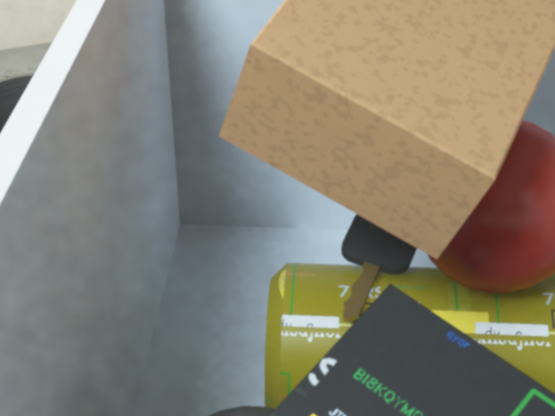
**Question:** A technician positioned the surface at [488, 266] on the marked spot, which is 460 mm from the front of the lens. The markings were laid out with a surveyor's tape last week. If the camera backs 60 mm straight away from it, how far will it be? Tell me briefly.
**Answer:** That would be 520 mm.

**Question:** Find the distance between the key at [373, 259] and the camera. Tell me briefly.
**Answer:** Seen from the camera, the key at [373, 259] lies at a depth of 510 mm.

